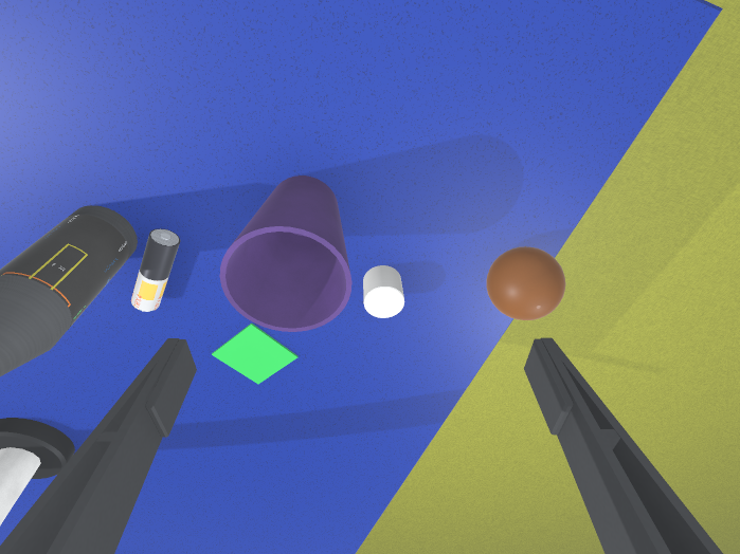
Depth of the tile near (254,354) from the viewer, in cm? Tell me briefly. Looks like 38.1 centimetres.
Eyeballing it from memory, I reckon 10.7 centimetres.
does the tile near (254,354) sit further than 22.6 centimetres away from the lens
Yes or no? yes
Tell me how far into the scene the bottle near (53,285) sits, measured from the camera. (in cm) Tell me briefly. Roughly 22.8 centimetres.
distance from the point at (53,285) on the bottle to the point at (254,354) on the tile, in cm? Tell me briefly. I'd say 18.2 centimetres.
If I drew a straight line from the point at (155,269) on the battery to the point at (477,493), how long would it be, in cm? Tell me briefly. That's roughly 223 centimetres.
